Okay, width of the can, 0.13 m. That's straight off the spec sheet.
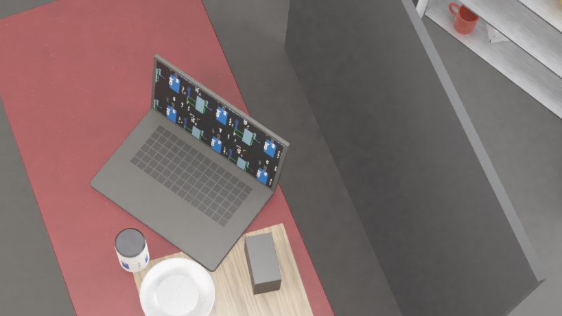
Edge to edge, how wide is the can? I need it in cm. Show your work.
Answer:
Physical span ≈ 13.0 cm (given)
So the width is 13.0 cm.
